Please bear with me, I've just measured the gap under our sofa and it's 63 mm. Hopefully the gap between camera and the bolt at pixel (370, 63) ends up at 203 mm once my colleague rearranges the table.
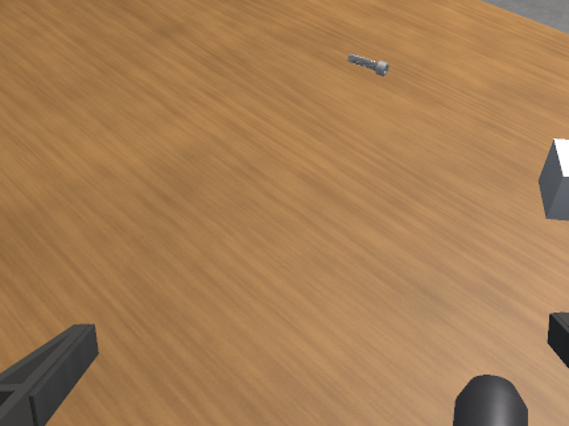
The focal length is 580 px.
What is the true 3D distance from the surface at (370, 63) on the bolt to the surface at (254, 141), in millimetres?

Between the surface at (370, 63) on the bolt and the surface at (254, 141), the distance is 87 mm.

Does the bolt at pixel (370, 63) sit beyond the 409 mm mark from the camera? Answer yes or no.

No.

